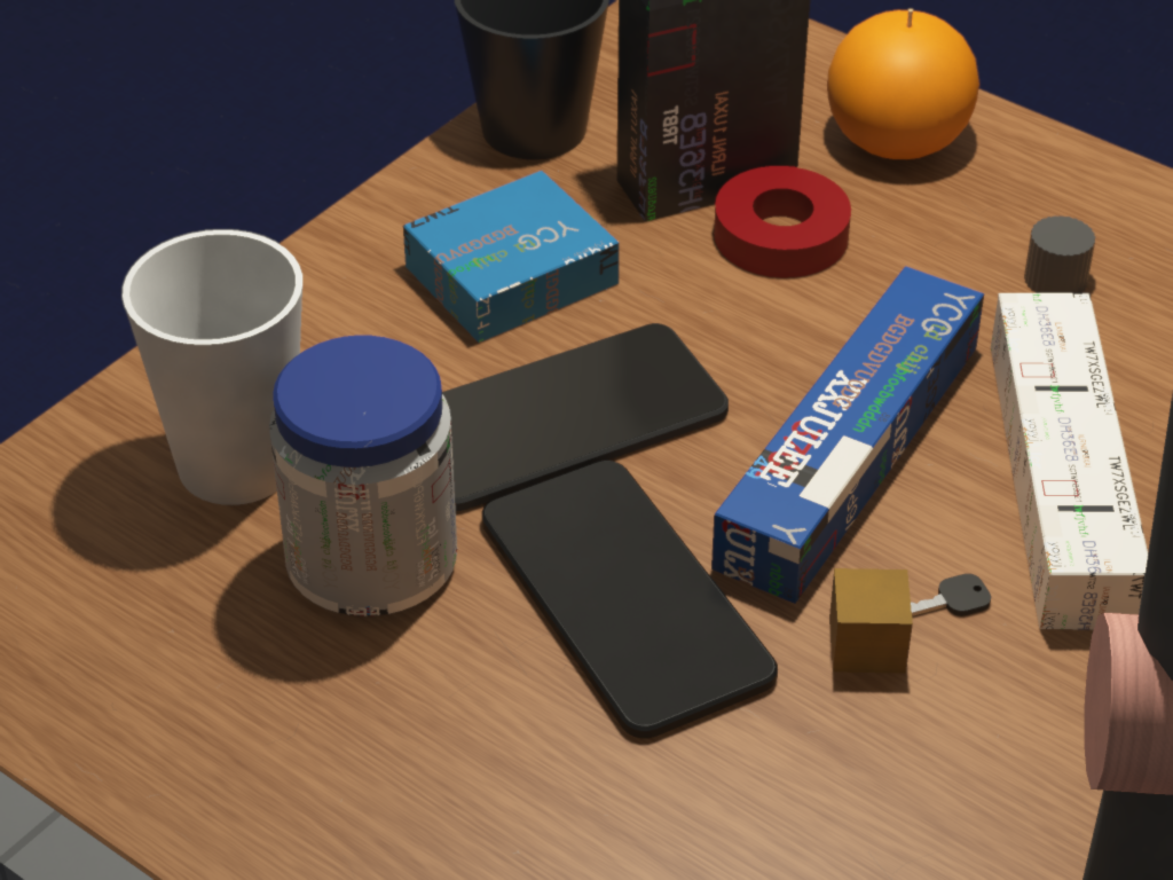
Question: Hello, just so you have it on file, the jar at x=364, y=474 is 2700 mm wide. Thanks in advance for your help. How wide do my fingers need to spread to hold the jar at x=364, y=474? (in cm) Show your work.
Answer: 2700 mm can't be right, so I'll go by the picture.
Depth ≈ 104.9 cm
Edges: (276, 484), (452, 466)
Span in pixels = √((452 − 276)² + (484 − 466)²) = 177 px
Focal length ≈ 2430 px
True span = depth × span in pixels ÷ focal length = 104.9 × 177 ÷ 2430 = 7.6 cm
